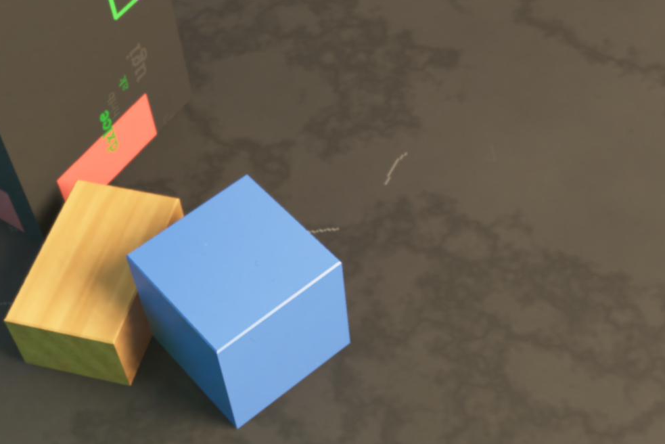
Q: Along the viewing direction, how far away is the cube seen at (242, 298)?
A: 0.326 metres
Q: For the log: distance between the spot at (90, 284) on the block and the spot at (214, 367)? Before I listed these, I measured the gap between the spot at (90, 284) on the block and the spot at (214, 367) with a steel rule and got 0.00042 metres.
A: That 0.00042 metres doesn't fit this picture. I'd estimate 0.05 metres.
